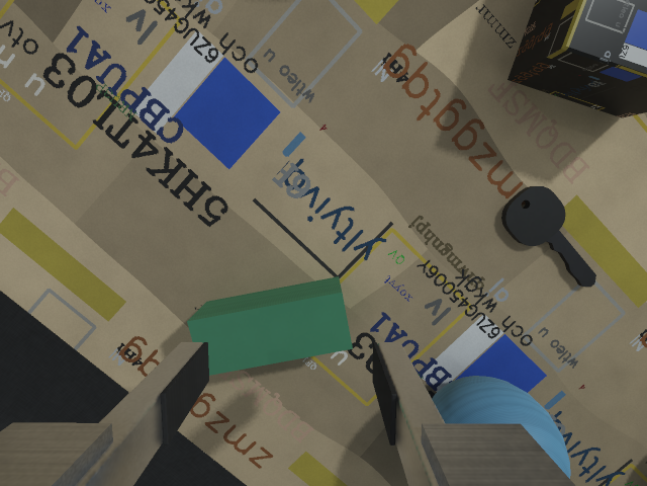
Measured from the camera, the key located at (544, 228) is 6 inches away.
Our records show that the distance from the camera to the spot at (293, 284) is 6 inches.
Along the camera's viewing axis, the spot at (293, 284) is 6 inches out.
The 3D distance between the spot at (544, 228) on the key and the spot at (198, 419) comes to 7 inches.
